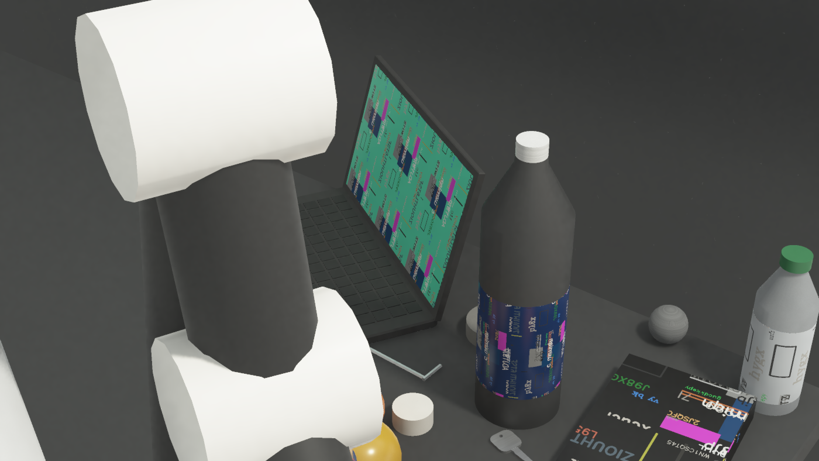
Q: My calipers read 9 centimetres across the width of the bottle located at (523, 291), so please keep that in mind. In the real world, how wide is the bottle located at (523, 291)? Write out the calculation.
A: Physical size = 9.0 cm, as given
So the width is 9.0 cm.
